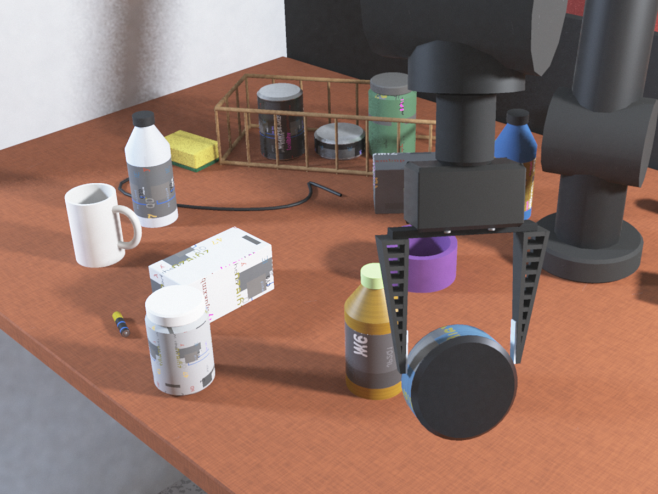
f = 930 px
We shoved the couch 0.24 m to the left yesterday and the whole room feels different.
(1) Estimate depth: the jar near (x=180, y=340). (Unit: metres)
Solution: 0.959
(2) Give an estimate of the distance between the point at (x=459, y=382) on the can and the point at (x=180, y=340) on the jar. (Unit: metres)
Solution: 0.363
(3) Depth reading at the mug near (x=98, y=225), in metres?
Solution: 1.213
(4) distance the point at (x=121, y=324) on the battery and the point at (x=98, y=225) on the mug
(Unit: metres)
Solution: 0.17
